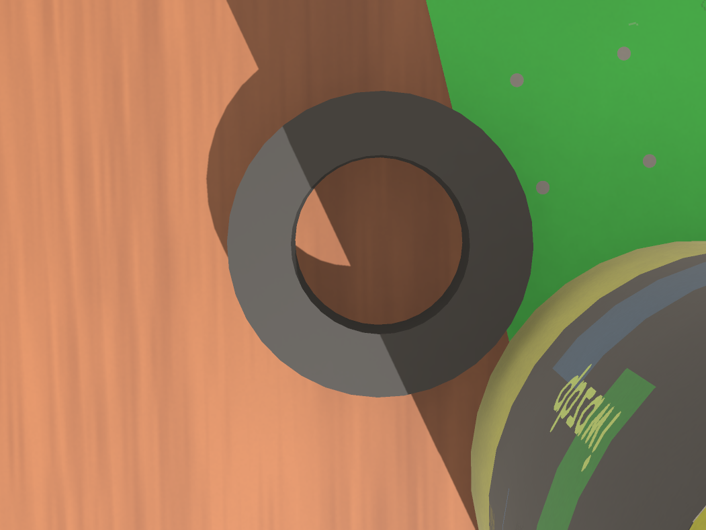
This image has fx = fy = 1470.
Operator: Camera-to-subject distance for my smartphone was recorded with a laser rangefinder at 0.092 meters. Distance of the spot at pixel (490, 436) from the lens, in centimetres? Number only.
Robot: 25.6
